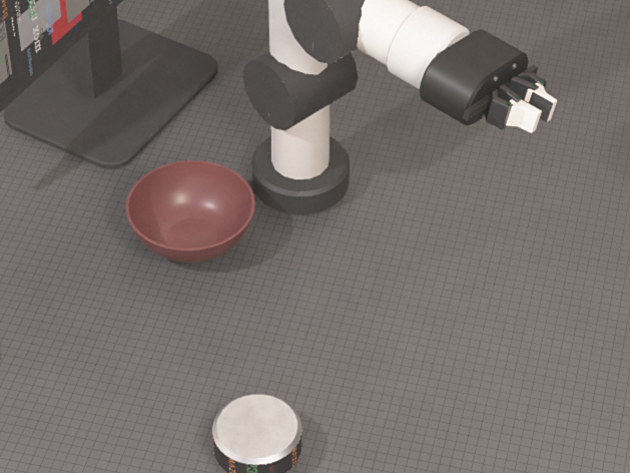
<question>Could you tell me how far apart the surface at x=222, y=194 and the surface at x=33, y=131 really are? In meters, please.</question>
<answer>0.25 metres</answer>
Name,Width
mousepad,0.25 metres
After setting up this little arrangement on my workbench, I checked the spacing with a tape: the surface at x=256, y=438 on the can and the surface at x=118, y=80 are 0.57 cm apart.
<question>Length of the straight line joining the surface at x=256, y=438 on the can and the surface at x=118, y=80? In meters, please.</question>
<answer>0.57 cm can't be right. It looks like about 0.57 metres.</answer>
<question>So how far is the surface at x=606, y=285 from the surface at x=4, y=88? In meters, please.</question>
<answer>0.66 metres</answer>
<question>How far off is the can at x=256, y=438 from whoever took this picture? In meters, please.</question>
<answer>1.79 metres</answer>
